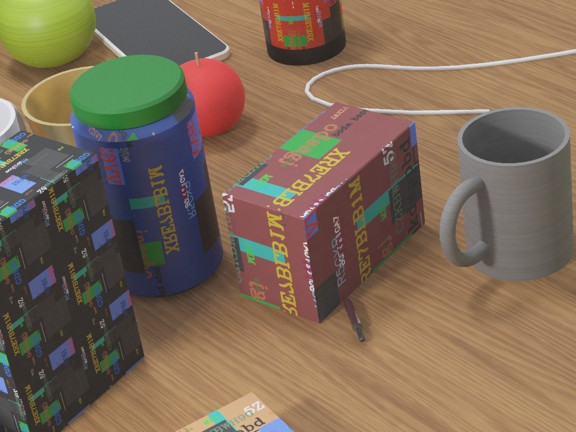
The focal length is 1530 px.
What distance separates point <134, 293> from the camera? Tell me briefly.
1.012 m.
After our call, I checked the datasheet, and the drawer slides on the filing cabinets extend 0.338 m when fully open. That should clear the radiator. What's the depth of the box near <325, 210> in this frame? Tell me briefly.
0.941 m or so.
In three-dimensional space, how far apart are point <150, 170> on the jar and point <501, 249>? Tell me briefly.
roughly 0.227 m
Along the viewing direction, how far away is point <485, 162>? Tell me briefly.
0.937 m from the camera.
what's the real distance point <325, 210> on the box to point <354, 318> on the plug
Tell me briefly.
Estimated: 0.072 m.
